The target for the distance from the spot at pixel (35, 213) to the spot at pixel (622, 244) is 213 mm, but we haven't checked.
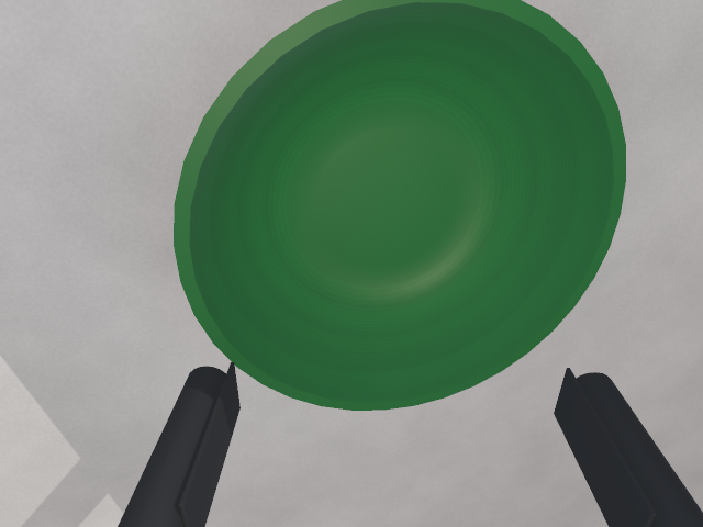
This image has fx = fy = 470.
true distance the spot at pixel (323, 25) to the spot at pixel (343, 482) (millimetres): 166
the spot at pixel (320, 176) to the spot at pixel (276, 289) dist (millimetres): 32
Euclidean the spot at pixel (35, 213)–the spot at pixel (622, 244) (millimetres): 168
